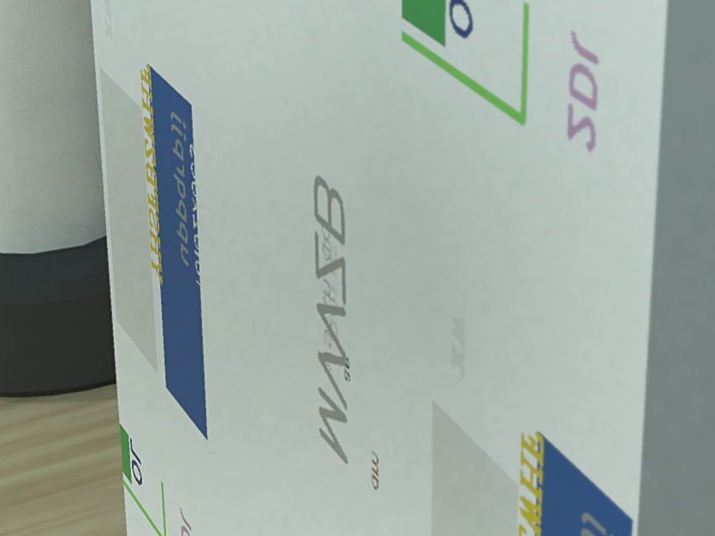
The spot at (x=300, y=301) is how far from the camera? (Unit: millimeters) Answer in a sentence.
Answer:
The z-distance from the camera to the spot at (x=300, y=301) is 317 millimetres.
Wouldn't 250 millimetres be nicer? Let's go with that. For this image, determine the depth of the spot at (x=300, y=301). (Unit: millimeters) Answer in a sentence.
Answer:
The z-distance from the camera to the spot at (x=300, y=301) is 317 millimetres.
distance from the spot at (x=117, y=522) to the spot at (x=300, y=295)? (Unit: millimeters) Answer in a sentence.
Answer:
As the crow flies, the spot at (x=117, y=522) to the spot at (x=300, y=295) is 235 millimetres.
